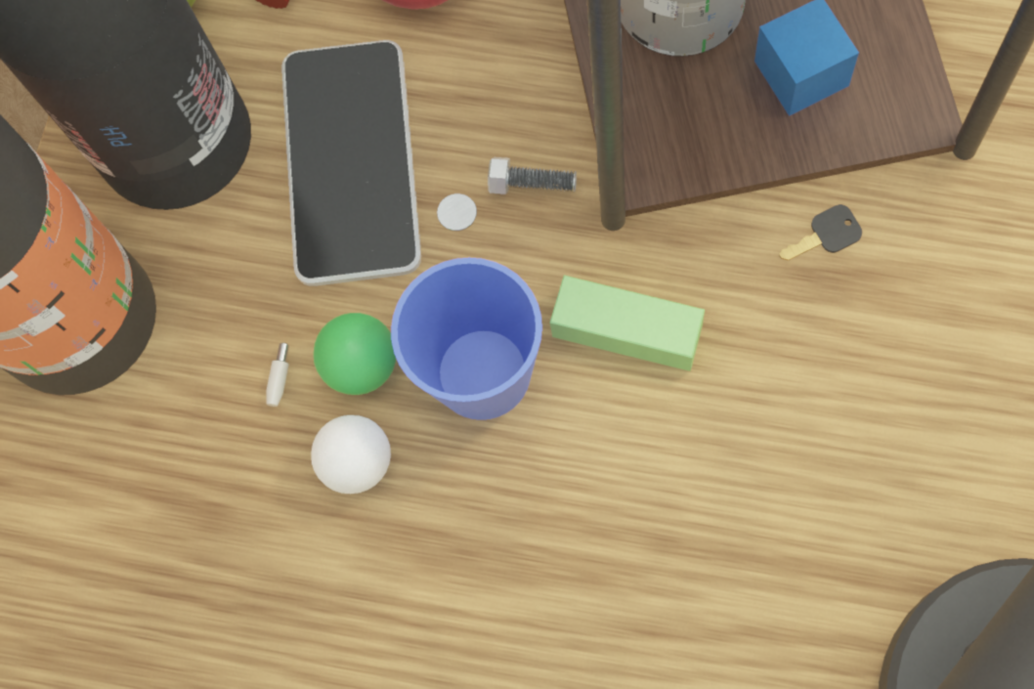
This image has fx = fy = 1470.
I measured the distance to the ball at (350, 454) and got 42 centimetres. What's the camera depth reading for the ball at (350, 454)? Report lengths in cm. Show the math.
Distance = 42.0 cm (your figure)
No estimate is needed, so the answer is 42.0 cm.
